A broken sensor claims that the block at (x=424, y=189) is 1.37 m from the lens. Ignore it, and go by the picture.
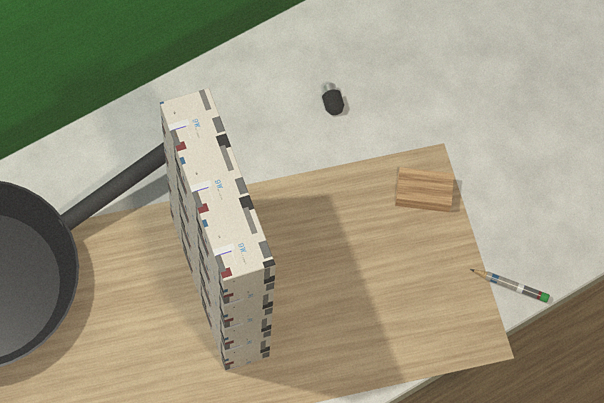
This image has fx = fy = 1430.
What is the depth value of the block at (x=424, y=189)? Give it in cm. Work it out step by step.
Physical size ≈ 6.6 cm
Edge pixels: (397, 186), (451, 192)
Apparent size = √((451 − 397)² + (192 − 186)²) = 54 px
Distance = focal length × physical size ÷ apparent size = 1430 × 6.6 ÷ 54 = 174.8 cm
